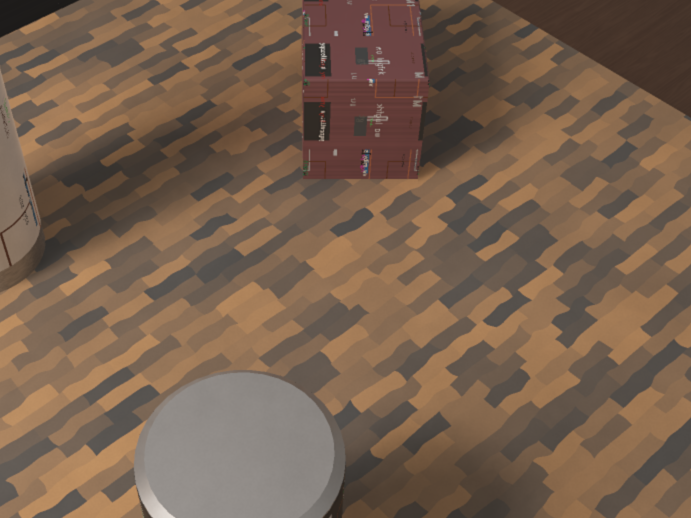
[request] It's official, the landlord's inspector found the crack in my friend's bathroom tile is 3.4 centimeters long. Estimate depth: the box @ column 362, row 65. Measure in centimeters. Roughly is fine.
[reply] ~57 centimeters
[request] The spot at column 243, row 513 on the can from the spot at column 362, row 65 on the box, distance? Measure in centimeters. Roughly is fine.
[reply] ~29 centimeters
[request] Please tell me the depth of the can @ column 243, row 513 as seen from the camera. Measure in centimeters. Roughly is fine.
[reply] ~35 centimeters
